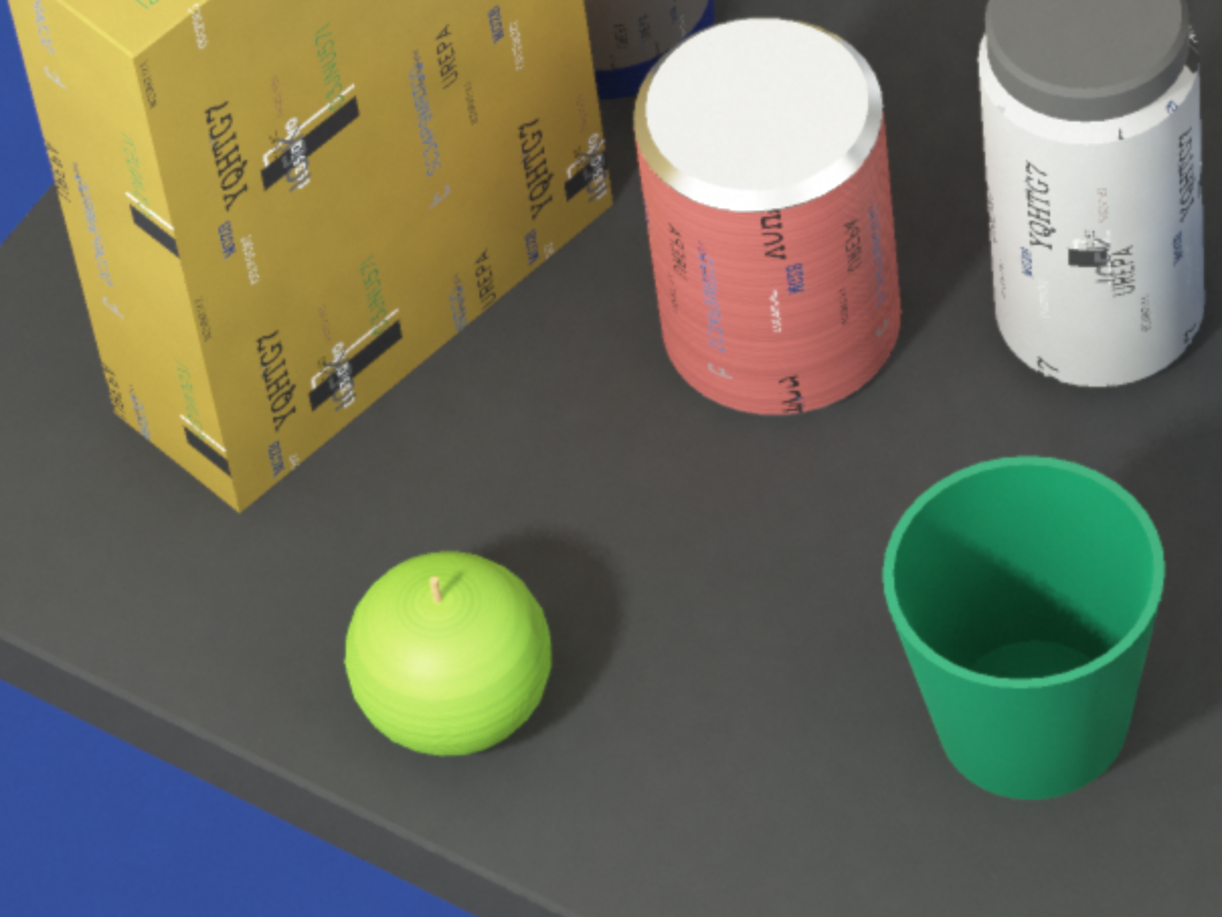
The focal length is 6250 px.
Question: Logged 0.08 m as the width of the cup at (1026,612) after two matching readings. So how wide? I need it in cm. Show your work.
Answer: Physical span = 8.0 cm (your figure)
There's nothing to calculate: the width is 8.0 cm.
